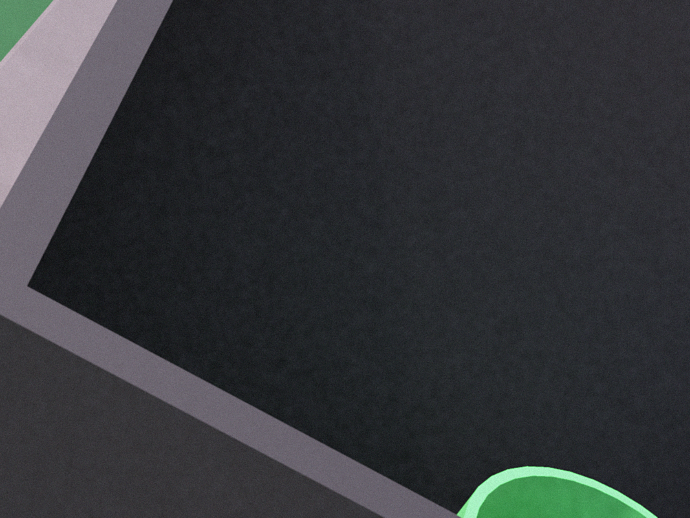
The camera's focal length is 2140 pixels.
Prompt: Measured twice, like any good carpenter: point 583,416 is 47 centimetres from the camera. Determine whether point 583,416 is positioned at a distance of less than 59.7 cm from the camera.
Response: Yes.

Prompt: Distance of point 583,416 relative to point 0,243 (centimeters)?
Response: Straight line: 26 cm.

